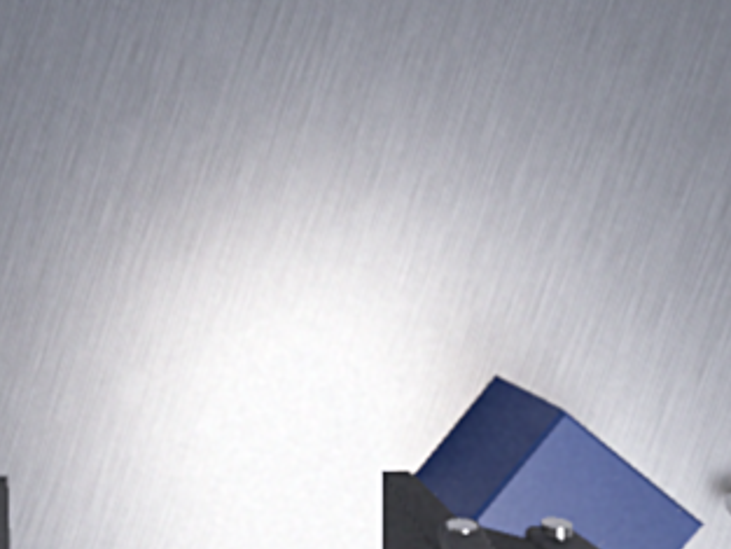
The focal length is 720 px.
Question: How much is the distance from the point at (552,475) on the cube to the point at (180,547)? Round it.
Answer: Around 12 cm, point to point.

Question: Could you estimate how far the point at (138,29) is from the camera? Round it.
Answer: Its depth is about 21 cm.

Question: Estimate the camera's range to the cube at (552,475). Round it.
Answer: 19 cm, roughly.

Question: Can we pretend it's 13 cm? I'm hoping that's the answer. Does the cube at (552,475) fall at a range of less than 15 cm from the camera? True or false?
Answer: false

